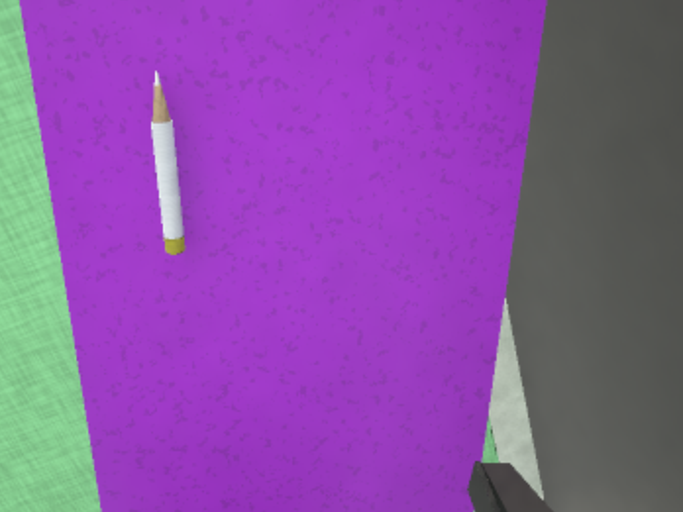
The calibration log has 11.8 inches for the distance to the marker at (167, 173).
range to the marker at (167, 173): 11.8 inches.
